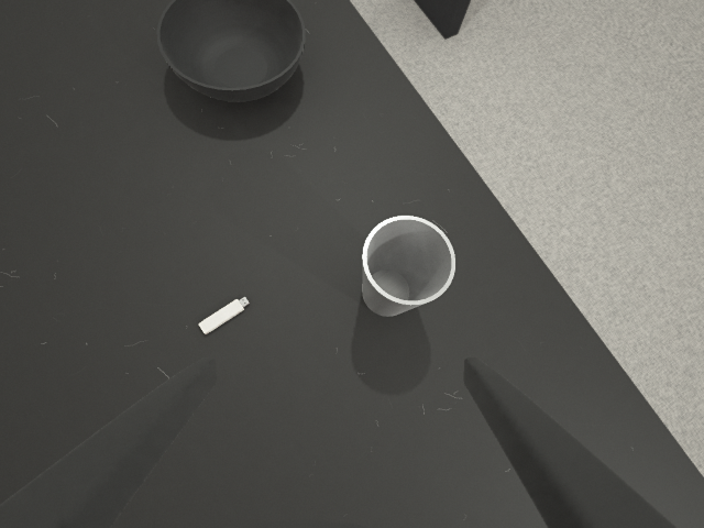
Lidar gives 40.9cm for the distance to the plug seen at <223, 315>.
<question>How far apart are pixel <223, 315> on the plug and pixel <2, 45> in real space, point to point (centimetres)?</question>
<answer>I get 45.4 cm.</answer>
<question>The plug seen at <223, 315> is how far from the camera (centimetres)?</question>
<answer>Using the given value, 40.9 cm.</answer>
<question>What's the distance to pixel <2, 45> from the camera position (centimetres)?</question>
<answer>49.7 cm.</answer>
